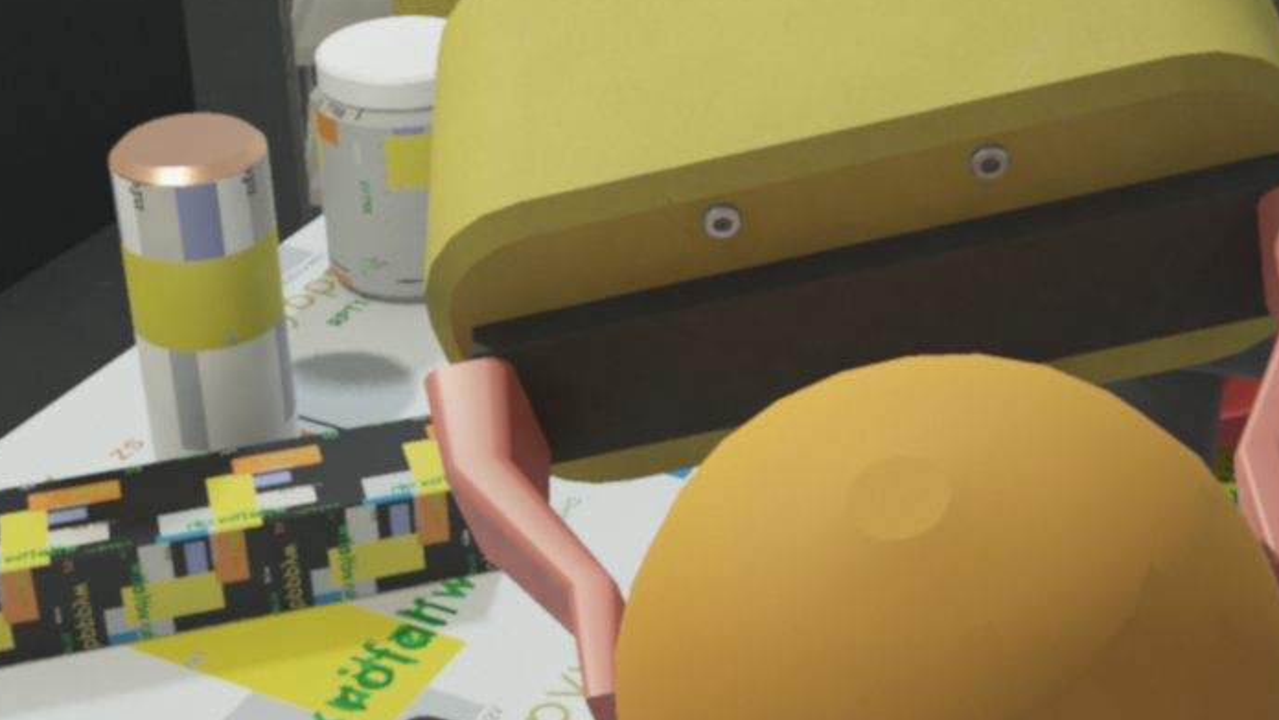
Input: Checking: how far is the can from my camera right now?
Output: about 711 millimetres
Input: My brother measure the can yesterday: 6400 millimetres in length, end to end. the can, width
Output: about 52 millimetres
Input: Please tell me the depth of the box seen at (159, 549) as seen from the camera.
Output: about 671 millimetres
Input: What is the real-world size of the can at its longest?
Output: 6400 millimetres can't be right. It looks like about 118 millimetres.
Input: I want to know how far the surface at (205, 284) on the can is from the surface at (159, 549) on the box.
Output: about 93 millimetres
